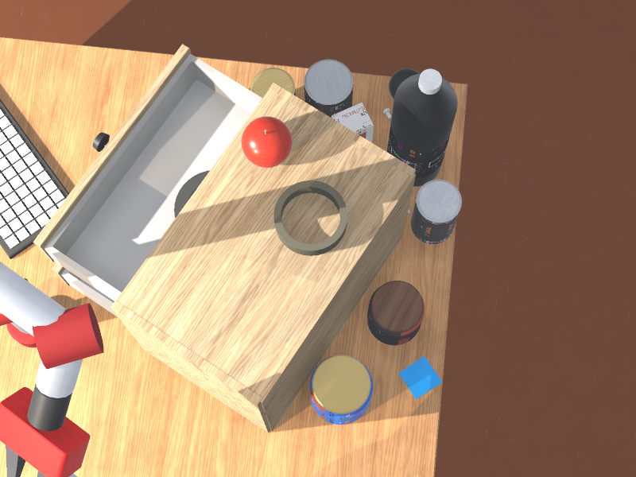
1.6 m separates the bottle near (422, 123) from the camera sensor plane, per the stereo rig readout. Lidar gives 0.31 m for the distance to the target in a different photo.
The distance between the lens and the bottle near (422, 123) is 1.6 m.
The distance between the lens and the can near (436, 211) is 1.69 m.
